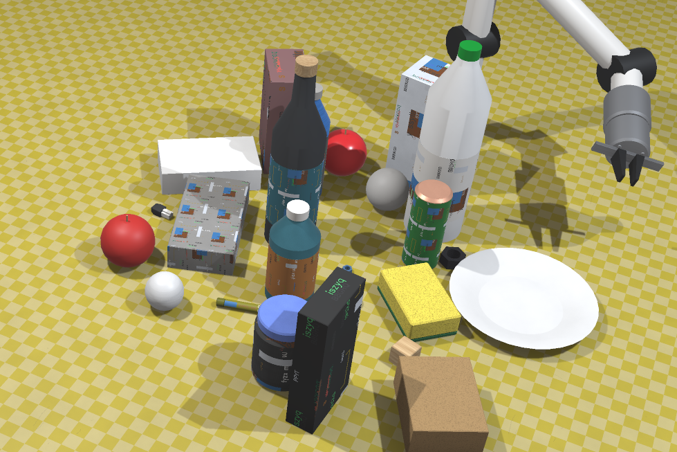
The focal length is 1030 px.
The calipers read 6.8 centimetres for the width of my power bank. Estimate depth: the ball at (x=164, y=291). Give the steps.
Real size ~ 5.1 cm
Edges: (145, 291), (183, 291)
Size in the image = 183 - 145 = 38 px
Distance from the camera = focal length * real size / size in the image = 1030 * 5.1 / 38 = 138.2 cm
